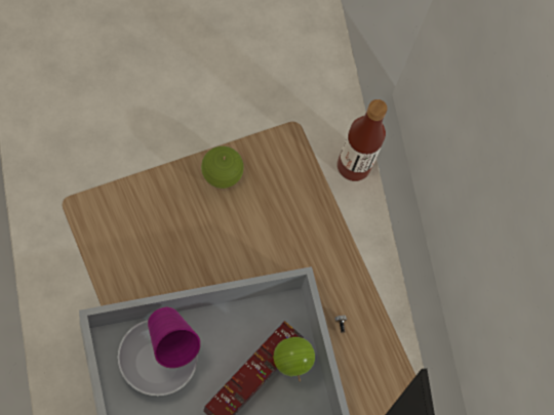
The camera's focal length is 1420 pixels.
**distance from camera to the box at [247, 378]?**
226 centimeters.

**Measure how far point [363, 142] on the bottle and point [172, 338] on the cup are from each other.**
44 centimeters.

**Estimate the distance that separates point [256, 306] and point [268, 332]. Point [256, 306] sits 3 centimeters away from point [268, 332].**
3 centimeters.

